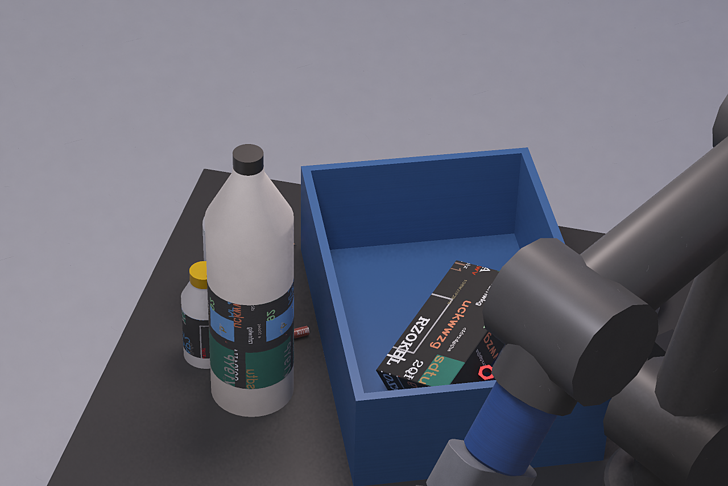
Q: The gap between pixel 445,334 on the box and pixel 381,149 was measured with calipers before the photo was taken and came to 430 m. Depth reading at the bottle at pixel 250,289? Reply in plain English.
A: 1.95 m from the camera.
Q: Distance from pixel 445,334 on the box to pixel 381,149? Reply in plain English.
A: 430 m can't be right. It looks like about 1.4 m.
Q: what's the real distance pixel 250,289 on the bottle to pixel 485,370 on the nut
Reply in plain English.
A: Just about 0.27 m.
